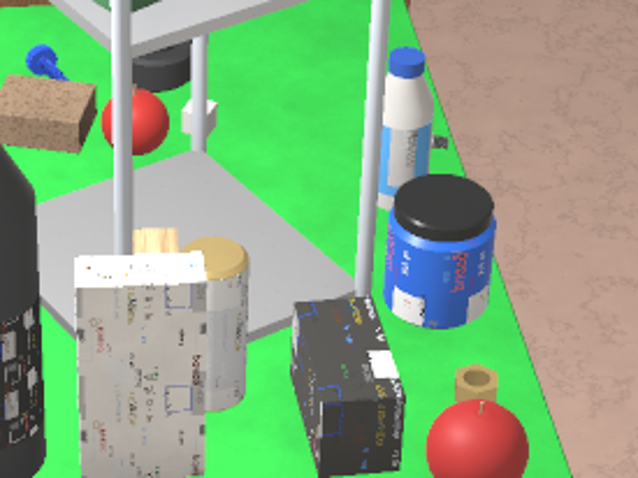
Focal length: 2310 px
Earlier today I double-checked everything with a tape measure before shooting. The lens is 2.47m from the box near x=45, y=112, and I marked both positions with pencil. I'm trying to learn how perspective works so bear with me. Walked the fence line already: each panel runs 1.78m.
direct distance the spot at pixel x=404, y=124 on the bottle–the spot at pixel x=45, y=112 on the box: 0.4m
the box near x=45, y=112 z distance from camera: 2.47m
